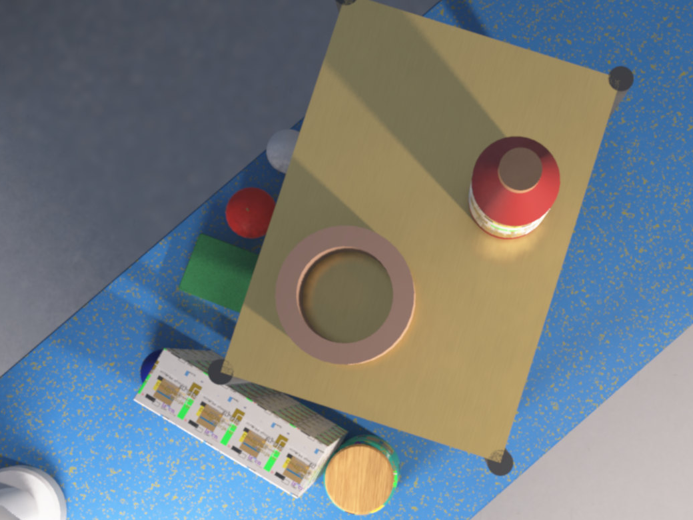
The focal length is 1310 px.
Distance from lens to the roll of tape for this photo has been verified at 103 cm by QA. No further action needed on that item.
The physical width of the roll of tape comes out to 11 cm.
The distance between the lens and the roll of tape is 103 cm.
